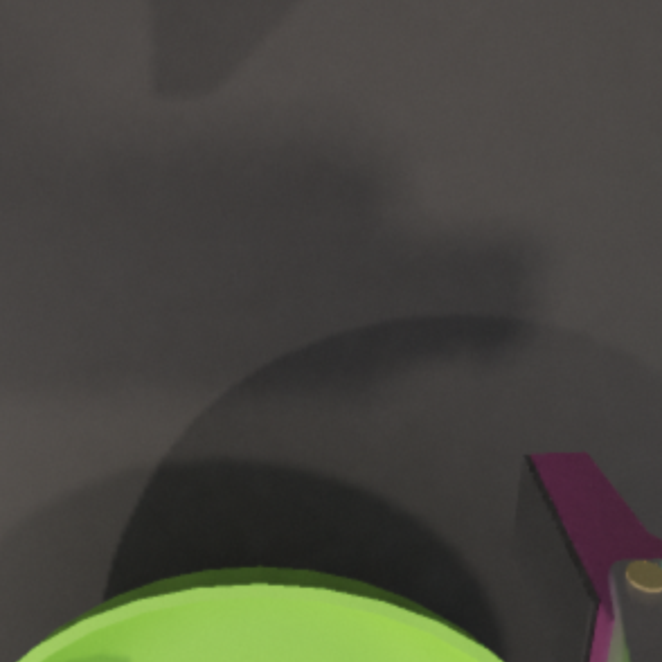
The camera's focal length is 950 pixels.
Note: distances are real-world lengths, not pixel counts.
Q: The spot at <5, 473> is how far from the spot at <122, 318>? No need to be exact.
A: 5 centimetres
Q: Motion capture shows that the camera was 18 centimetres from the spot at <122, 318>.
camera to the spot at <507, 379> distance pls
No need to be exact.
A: 19 centimetres
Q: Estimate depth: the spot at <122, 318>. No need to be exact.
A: 18 centimetres
